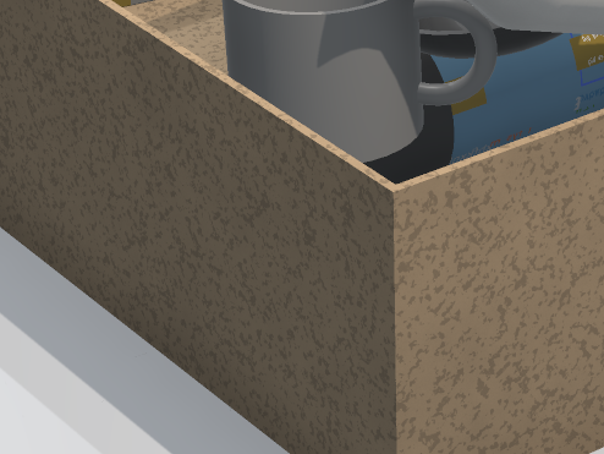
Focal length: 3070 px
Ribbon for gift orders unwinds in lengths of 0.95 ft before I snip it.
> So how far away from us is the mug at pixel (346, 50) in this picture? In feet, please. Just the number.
4.5
